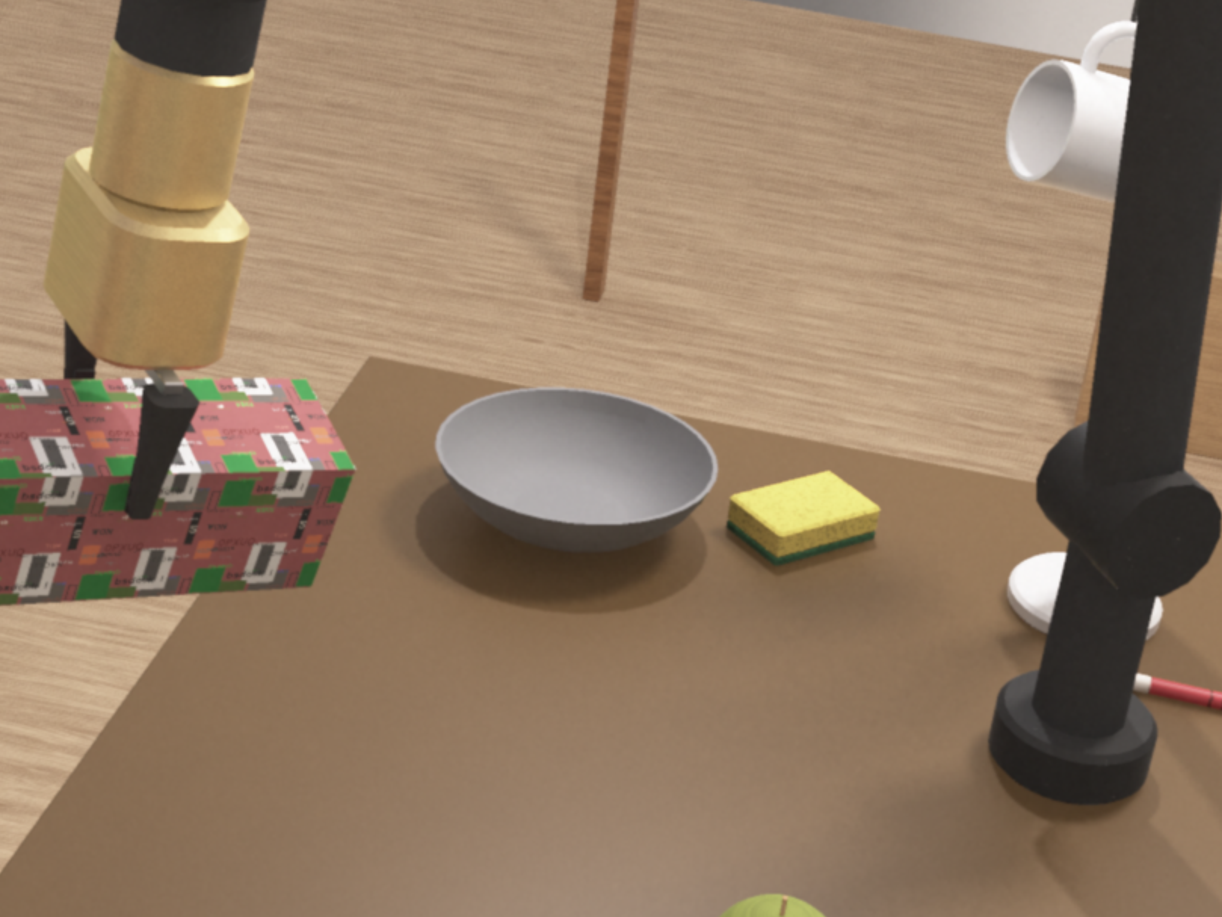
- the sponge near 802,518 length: 9 cm
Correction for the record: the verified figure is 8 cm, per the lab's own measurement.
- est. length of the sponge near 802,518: 8 cm
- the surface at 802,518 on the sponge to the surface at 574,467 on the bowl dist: 14 cm
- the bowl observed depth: 134 cm
